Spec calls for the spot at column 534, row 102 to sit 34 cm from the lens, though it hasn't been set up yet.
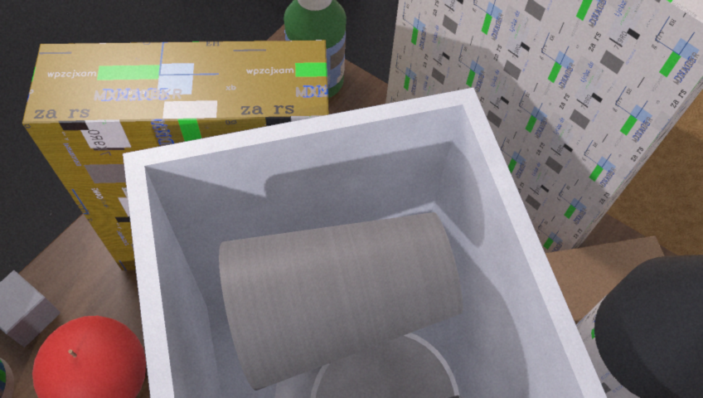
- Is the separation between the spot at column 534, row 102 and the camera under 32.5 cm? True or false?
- false
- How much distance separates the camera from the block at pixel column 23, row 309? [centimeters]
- 50.7 cm
